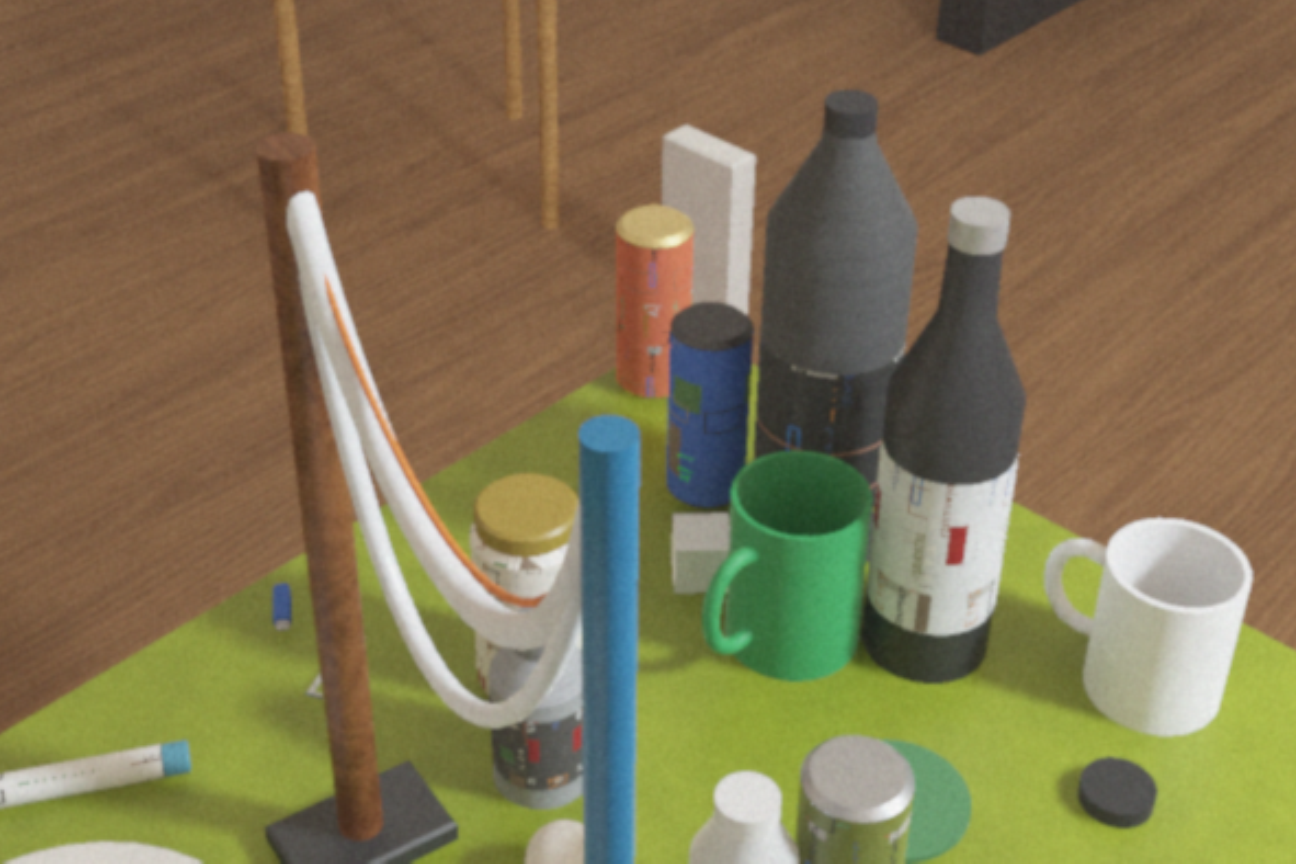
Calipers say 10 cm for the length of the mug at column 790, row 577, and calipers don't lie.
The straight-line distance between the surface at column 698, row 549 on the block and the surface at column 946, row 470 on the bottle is 14.6 cm.
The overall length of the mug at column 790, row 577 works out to 10 cm.
